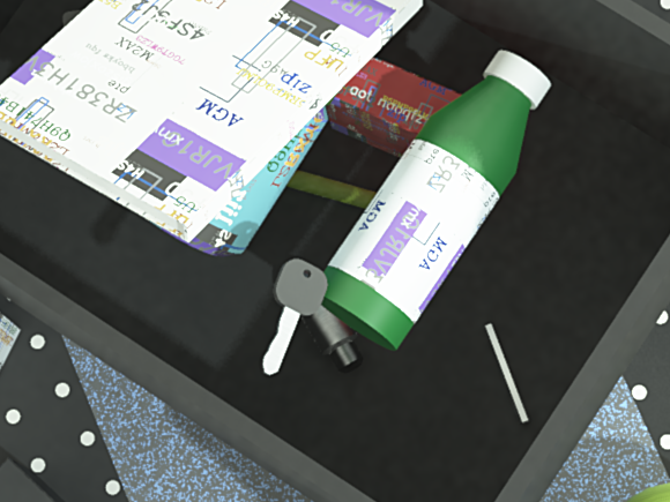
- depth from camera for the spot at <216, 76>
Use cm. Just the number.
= 112.8
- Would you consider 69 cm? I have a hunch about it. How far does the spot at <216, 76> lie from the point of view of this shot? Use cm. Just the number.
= 112.8
